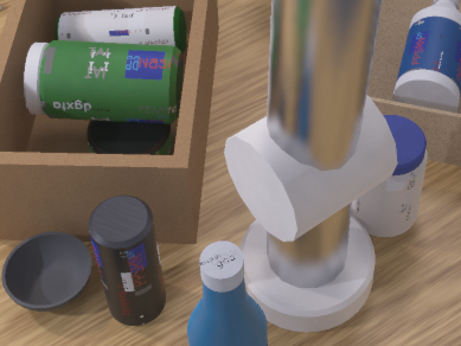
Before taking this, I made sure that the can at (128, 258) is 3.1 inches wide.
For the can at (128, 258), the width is 3.1 inches.
